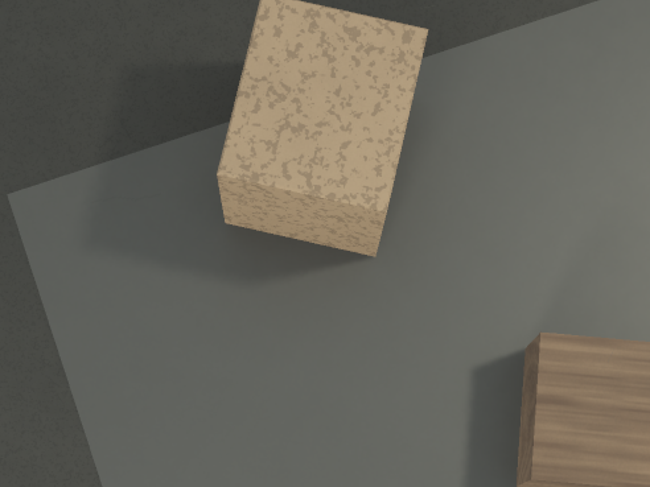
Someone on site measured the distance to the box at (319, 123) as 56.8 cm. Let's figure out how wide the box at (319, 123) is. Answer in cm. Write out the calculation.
Depth = 56.8 cm (given)
Edges: (234, 105), (401, 143)
Size in the image = sqrt((401 - 234)^2 + (143 - 105)^2) = 171 px
Focal length: about 1320 px
True size = depth * size in the image / focal length = 56.8 * 171 / 1320 = 7.4 cm
